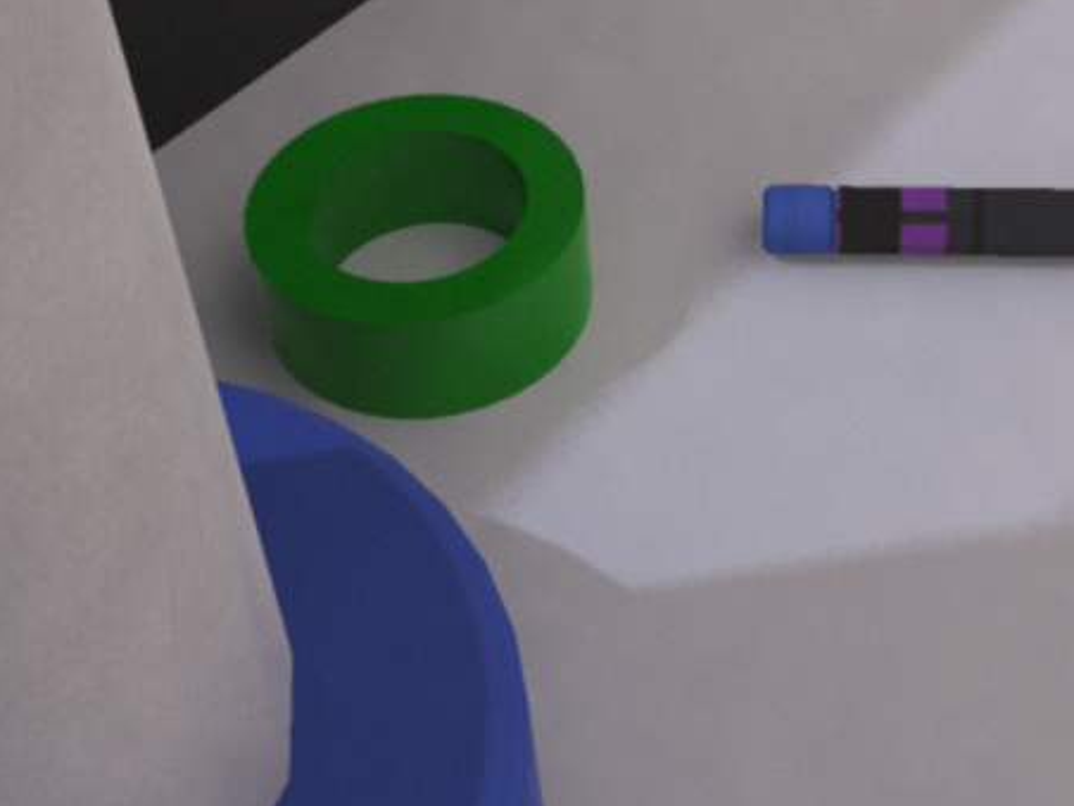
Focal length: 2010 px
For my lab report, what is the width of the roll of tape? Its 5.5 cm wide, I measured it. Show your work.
Actual size ≈ 5.5 cm, as given
There's nothing to calculate: the width is 5.5 cm.
